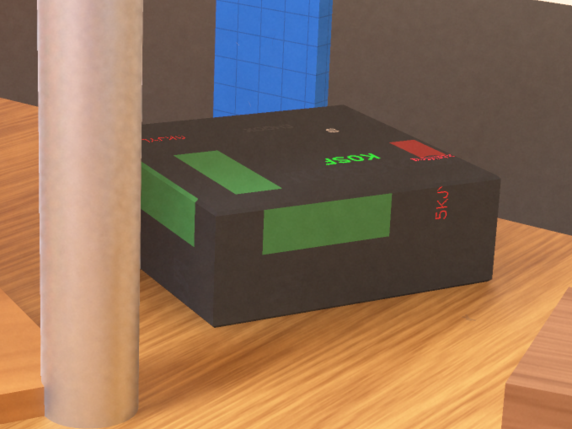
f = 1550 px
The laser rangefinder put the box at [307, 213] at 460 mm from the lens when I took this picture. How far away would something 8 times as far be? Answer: That would be 3680 mm.
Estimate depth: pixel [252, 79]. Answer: Depth: 2769 mm.
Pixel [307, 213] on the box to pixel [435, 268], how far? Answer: 54 mm
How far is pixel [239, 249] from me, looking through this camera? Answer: The camera is 452 mm from pixel [239, 249].
